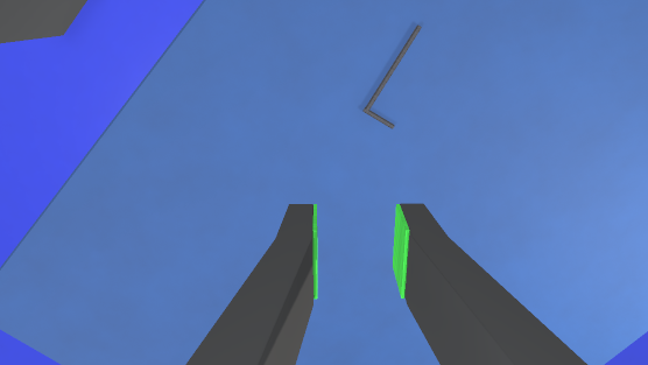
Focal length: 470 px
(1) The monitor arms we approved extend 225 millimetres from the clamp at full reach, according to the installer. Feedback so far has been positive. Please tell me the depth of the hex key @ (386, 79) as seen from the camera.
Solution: Roughly 410 millimetres from the viewpoint.
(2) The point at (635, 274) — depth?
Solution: Depth: 492 millimetres.
